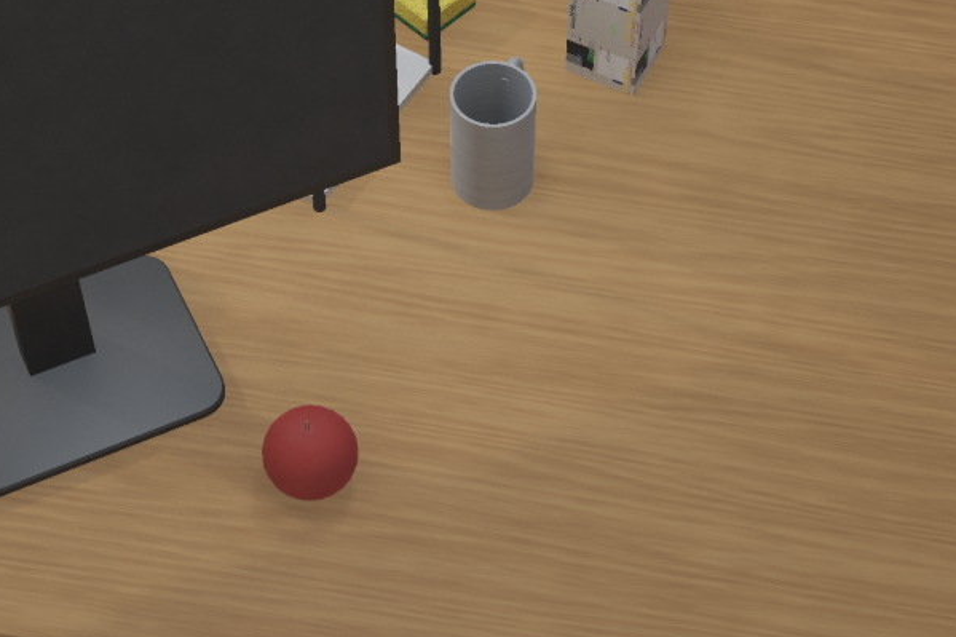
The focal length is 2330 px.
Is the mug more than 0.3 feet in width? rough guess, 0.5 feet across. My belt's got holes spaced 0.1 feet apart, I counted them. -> No
